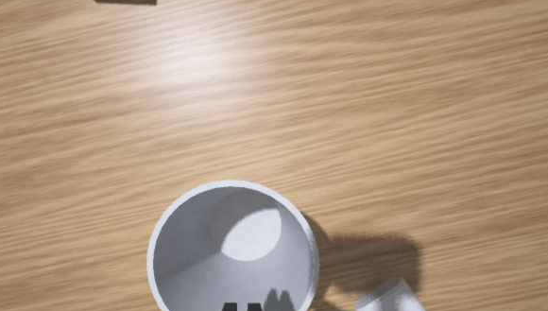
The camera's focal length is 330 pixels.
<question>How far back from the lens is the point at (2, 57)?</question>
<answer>22.8 cm.</answer>
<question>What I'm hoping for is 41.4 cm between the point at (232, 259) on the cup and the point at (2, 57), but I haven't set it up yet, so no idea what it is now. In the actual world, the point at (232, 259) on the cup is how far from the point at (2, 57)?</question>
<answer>21.7 cm.</answer>
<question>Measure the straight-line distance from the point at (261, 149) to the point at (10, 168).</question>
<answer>18.3 cm.</answer>
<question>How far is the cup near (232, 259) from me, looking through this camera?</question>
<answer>22.8 cm.</answer>
